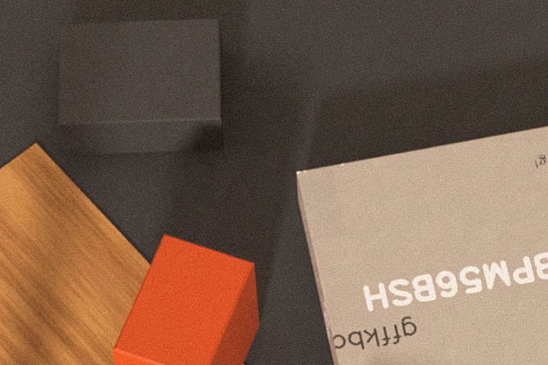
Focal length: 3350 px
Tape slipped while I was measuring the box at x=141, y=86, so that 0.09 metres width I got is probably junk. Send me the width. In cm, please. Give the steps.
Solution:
Distance from the camera ≈ 144.7 cm
Endpoints: (59, 89), (222, 83)
Apparent size = √((222 − 59)² + (89 − 83)²) = 163 px
True size = distance from the camera × apparent size / focal length = 144.7 × 163 / 3350 = 7.0 cm
